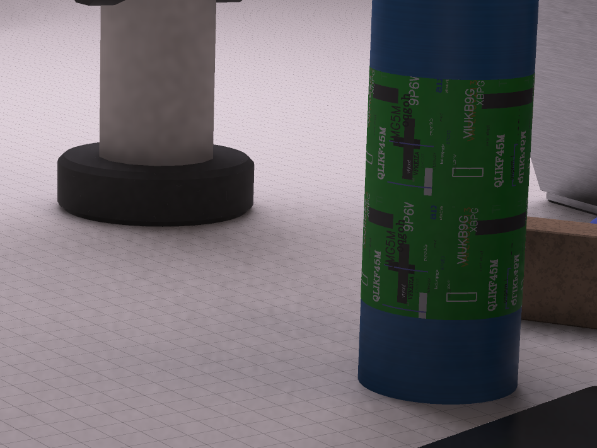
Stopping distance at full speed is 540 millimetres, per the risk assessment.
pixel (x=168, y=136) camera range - 1293 millimetres.
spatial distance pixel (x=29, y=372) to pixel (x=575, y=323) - 297 millimetres.
